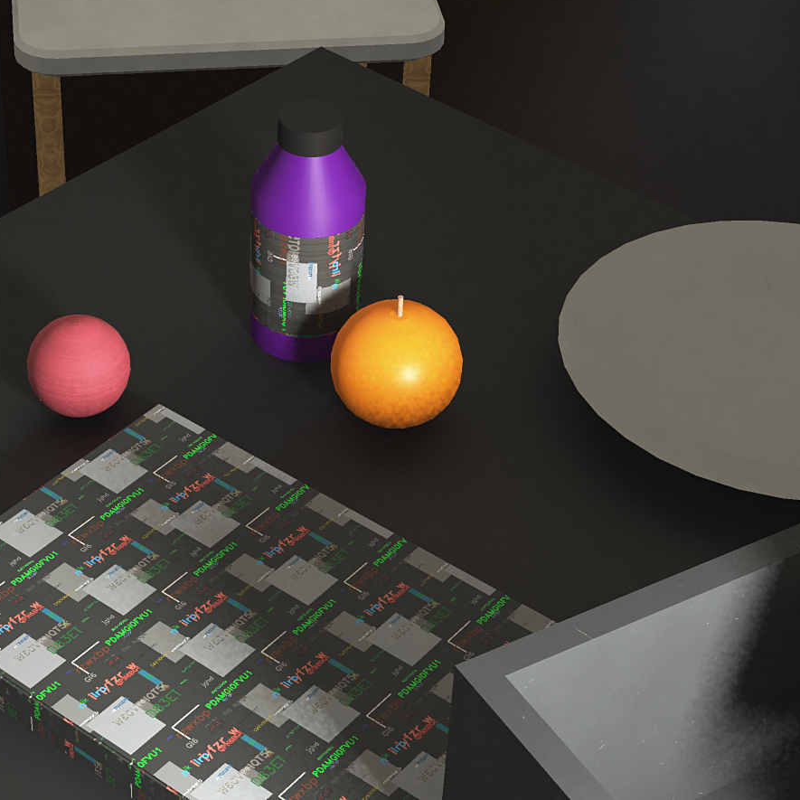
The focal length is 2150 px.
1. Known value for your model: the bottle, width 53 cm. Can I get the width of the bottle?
About 53 millimetres, going by the photo. Is 53 cm a typo?
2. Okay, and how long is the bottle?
129 millimetres
